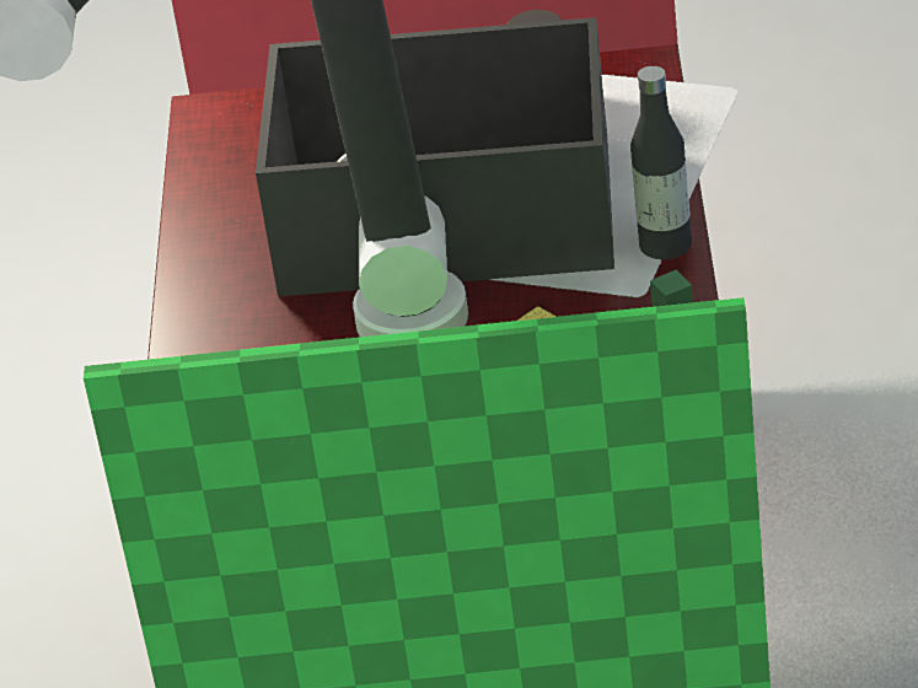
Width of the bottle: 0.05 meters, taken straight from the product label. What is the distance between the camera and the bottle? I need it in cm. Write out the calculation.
Physical size: about 5.0 cm (your figure)
Endpoints: (631, 165), (684, 160)
Apparent size = sqrt((684 - 631)^2 + (165 - 160)^2) = 53 px
Focal length: about 3000 px
Depth = focal length * physical size / apparent size = 3000 * 5.0 / 53 = 283.0 cm
